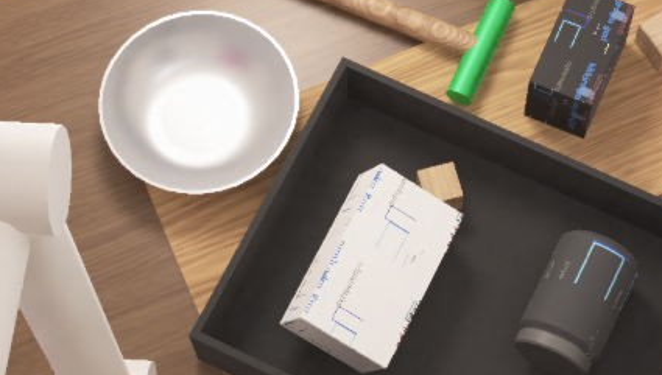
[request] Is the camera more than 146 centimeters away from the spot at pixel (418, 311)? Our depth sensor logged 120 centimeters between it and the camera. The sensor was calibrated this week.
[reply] no
